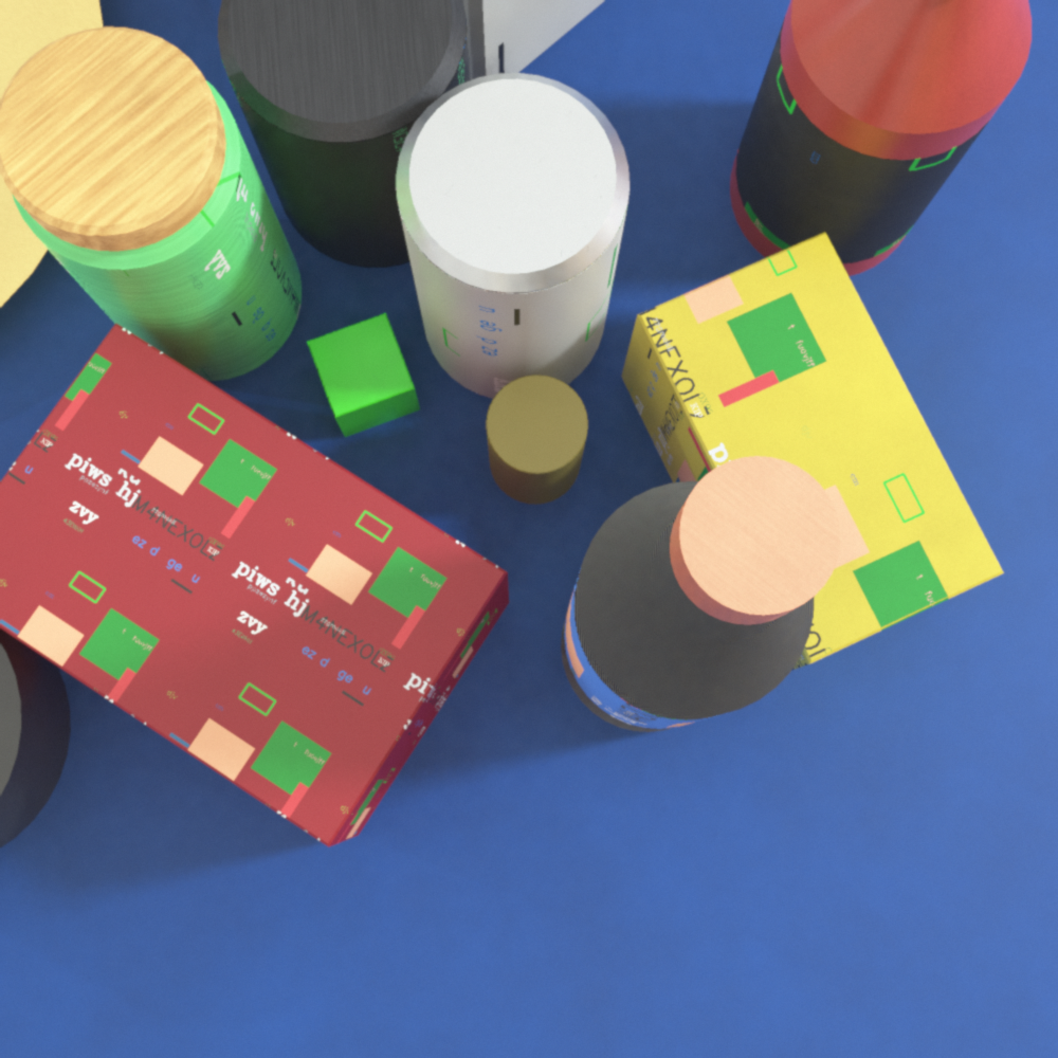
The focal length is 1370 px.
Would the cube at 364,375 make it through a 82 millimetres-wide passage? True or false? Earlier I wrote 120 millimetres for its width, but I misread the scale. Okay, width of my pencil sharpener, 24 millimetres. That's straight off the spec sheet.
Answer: True.
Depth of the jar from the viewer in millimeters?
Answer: About 364 millimetres.
